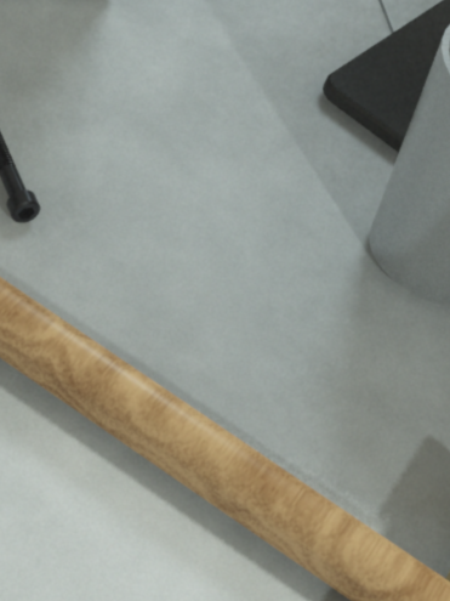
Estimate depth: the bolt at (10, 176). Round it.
53 cm

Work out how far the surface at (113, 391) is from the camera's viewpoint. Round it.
45 cm

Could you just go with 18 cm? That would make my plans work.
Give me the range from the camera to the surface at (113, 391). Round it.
45 cm

